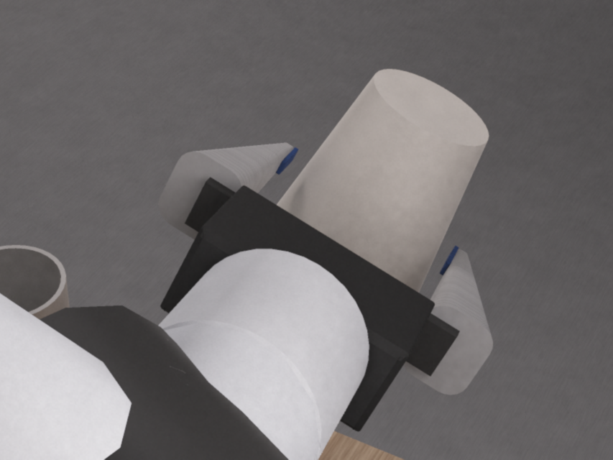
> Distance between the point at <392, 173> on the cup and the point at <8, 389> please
They're about 0.306 metres apart.
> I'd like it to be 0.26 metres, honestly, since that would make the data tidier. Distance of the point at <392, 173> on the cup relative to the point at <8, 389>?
Around 0.306 metres, point to point.
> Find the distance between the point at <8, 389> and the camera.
The depth is 0.358 metres.
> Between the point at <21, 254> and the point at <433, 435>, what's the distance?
Somewhere around 1.287 metres.
